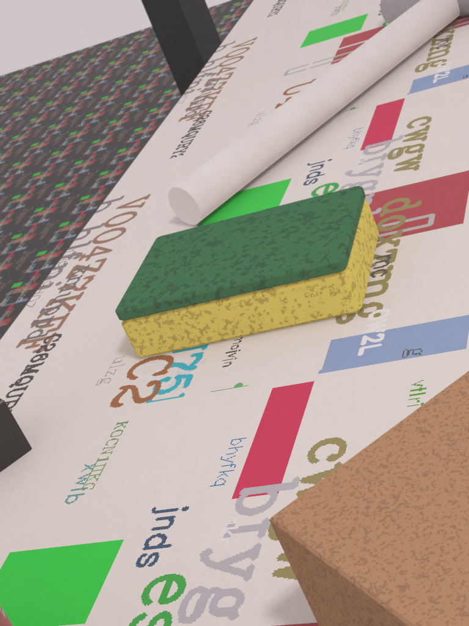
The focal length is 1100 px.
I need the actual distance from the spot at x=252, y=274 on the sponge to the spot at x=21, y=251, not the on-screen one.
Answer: 280.7 centimeters.
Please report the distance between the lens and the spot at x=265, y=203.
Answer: 61.4 centimeters.
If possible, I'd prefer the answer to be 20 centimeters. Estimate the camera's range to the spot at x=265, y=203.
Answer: 61.4 centimeters.
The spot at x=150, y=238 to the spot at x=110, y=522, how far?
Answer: 25.6 centimeters.
